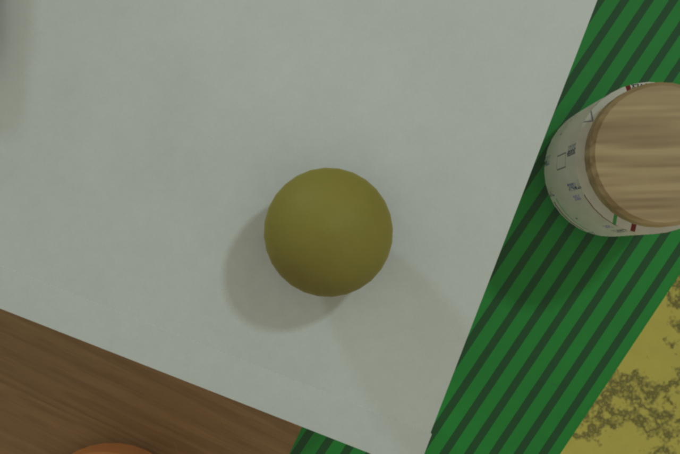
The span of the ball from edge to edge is 1.5 inches.
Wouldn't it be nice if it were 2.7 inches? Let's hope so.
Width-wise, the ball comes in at 1.5 inches.
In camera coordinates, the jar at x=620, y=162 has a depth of 19.8 inches.
